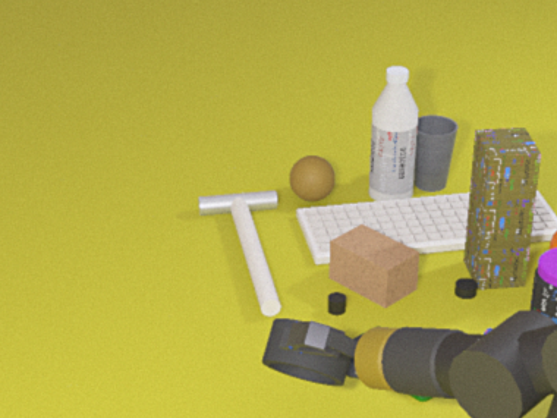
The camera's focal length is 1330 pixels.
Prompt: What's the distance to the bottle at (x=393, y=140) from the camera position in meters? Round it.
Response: about 1.9 metres

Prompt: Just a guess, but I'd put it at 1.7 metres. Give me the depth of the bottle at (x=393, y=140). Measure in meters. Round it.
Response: about 1.9 metres

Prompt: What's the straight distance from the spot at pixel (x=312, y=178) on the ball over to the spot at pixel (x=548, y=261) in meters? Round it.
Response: about 0.4 metres

